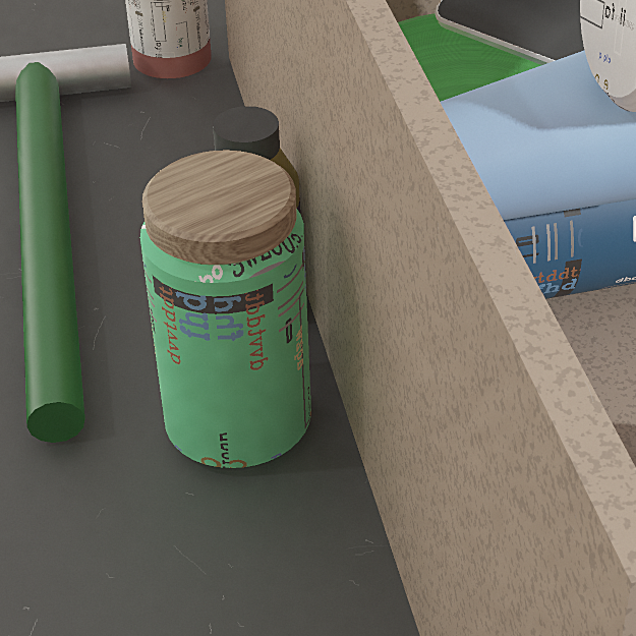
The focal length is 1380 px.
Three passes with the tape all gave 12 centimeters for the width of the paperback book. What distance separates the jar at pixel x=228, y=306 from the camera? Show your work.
Physical size ≈ 6.3 cm
Edges: (149, 312), (306, 306)
Size in pixels = √((306 − 149)² + (312 − 306)²) = 157 px
Distance from the camera = focal length × physical size ÷ size in pixels = 1380 × 6.3 ÷ 157 = 55.4 cm
